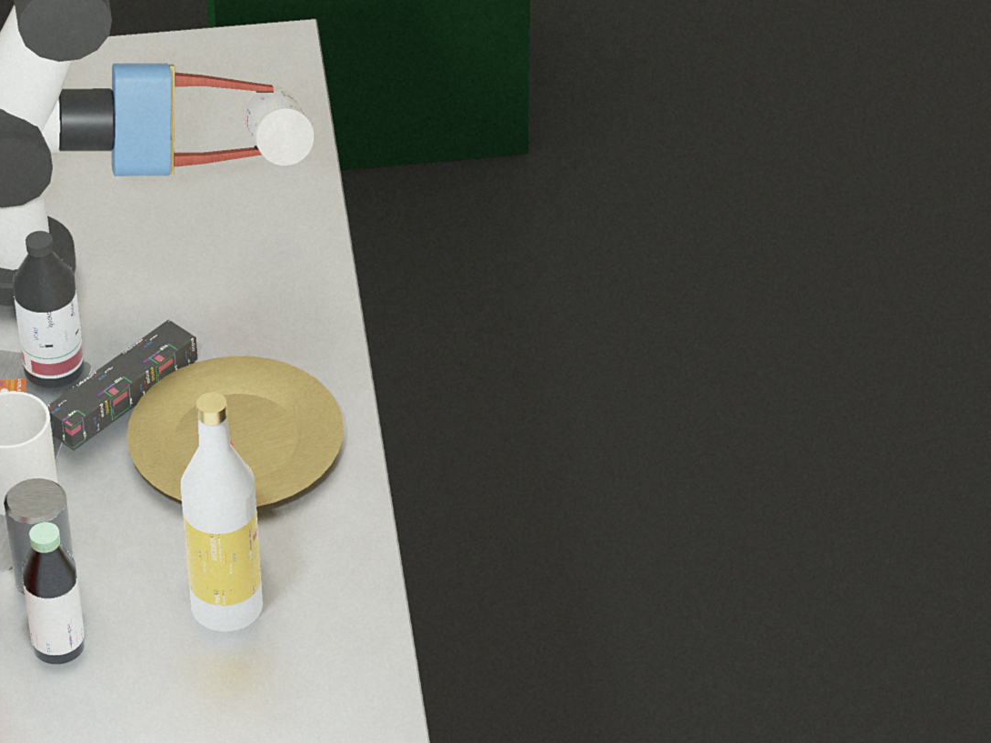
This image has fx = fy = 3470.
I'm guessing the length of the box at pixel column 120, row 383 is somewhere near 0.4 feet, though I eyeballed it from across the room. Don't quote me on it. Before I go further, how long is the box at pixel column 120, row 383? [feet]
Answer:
0.7 feet
